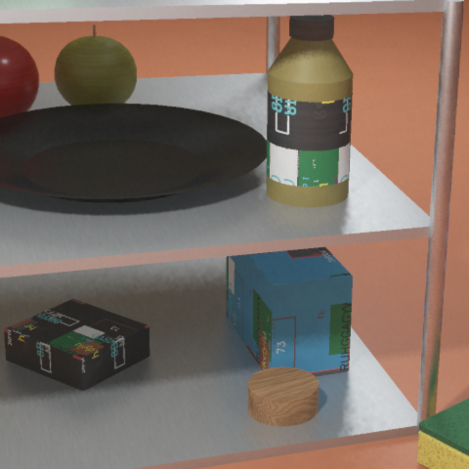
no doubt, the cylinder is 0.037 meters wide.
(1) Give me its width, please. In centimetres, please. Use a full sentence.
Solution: For the cylinder, the width is 3.7 centimeters.
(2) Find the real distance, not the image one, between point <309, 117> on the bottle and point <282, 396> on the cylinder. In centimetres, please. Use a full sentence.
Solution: The straight-line distance between point <309, 117> on the bottle and point <282, 396> on the cylinder is 14.8 centimeters.
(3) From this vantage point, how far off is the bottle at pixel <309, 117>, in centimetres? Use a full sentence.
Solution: The camera sees the bottle at pixel <309, 117> at a depth of 63.7 centimeters.
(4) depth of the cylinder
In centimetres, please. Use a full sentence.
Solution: Measured from the camera, the cylinder is 67.1 centimeters away.
